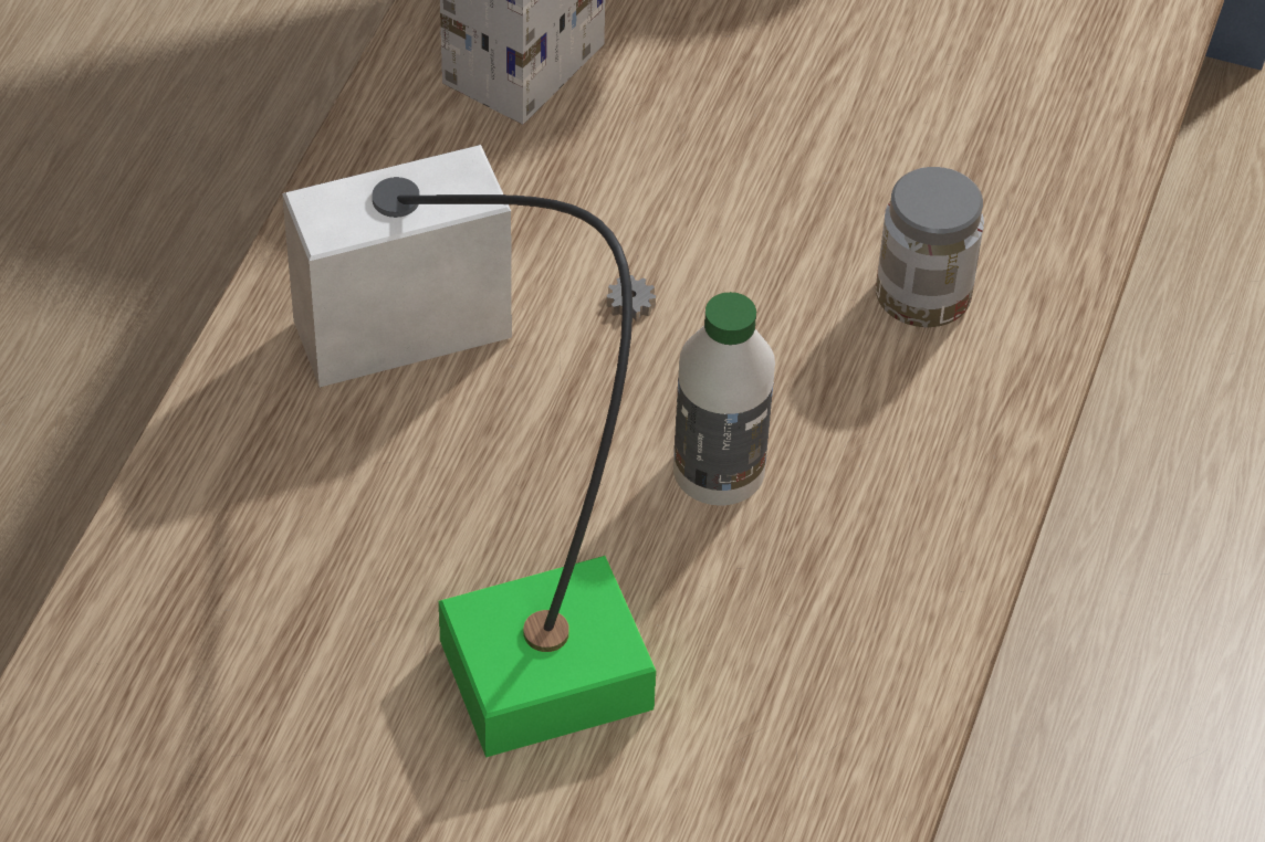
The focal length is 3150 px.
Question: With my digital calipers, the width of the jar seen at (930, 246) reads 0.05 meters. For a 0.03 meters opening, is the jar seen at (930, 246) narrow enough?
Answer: no

